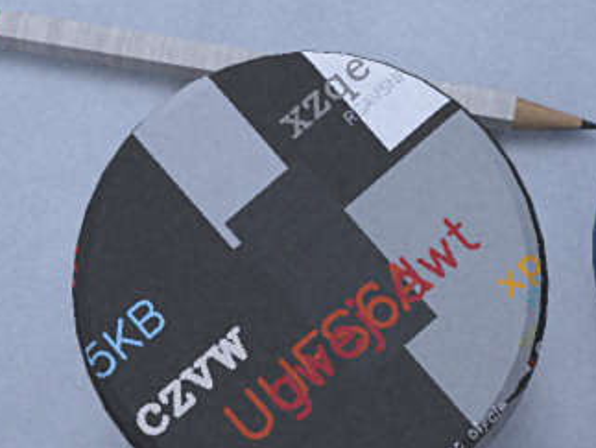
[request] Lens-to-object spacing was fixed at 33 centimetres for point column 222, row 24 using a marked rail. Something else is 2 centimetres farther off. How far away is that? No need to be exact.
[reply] 35 centimetres
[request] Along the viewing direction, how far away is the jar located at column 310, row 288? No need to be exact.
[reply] about 24 centimetres
